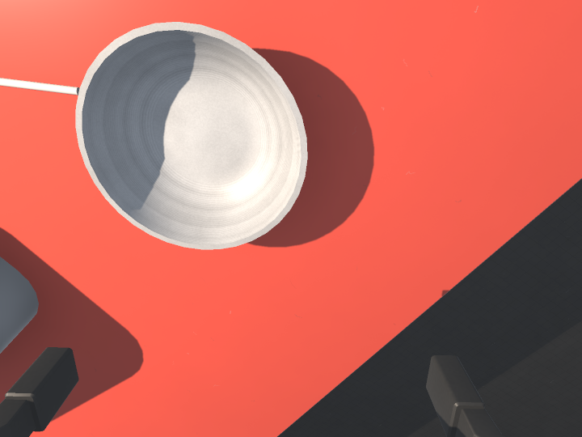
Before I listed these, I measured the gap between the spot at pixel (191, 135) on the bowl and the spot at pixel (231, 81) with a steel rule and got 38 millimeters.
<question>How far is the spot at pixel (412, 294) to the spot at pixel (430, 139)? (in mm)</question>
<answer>It comes to 105 millimeters.</answer>
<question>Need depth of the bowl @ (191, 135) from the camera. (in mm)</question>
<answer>211 millimeters from the camera.</answer>
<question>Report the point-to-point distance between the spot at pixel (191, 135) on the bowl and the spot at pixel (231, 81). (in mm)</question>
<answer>From what you told me, 38 millimeters.</answer>
